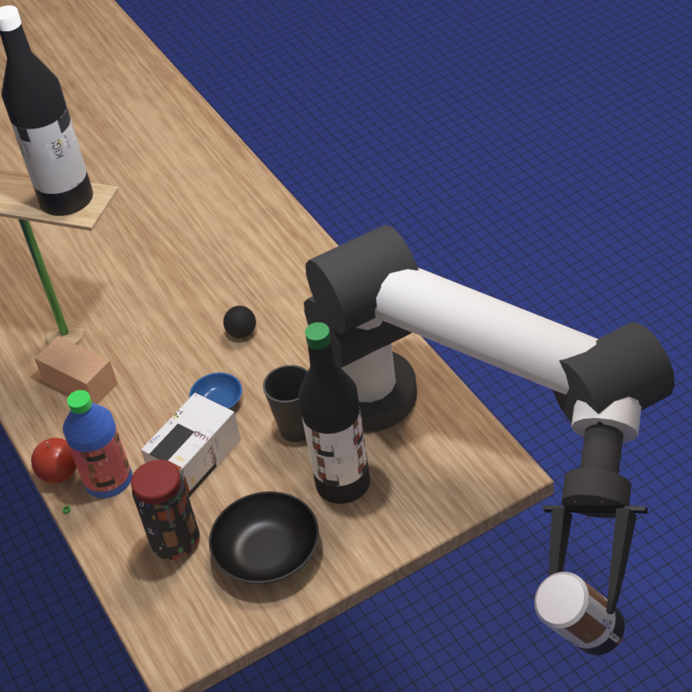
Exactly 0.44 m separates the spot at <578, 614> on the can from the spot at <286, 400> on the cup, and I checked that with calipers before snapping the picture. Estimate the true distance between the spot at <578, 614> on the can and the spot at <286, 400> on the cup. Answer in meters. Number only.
0.44
